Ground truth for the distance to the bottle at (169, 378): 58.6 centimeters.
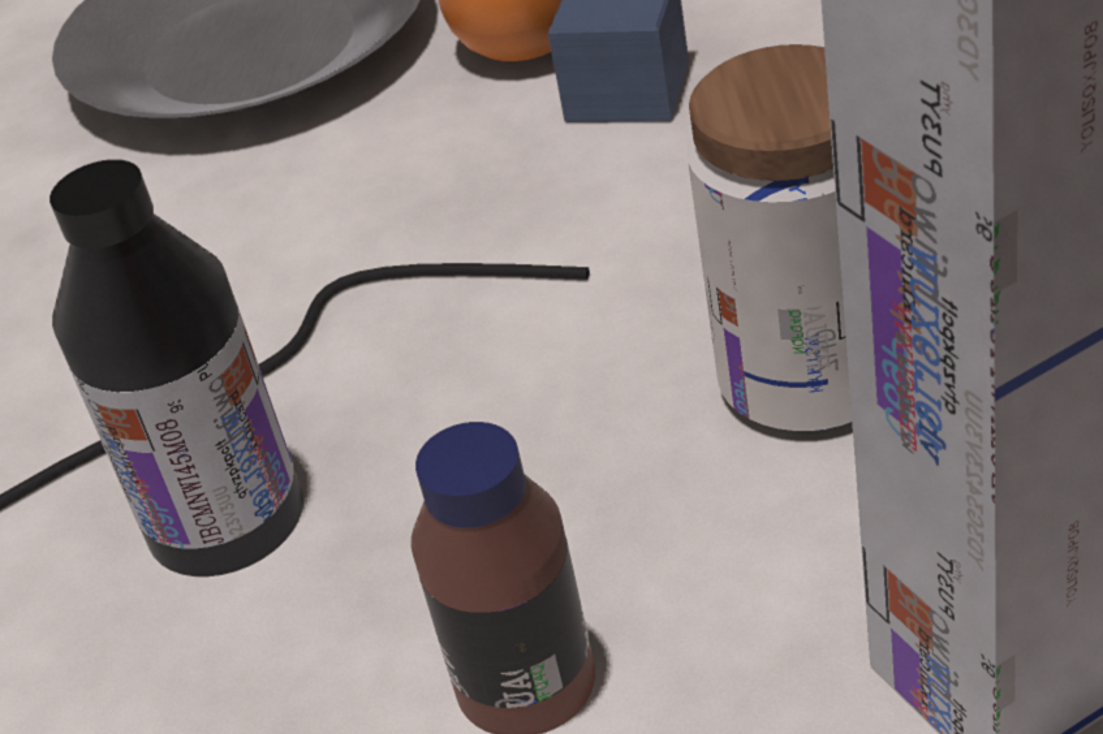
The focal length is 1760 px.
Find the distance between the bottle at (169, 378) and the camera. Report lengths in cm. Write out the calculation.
Distance from the camera = 58.6 cm (your figure)
So the depth is 58.6 cm.
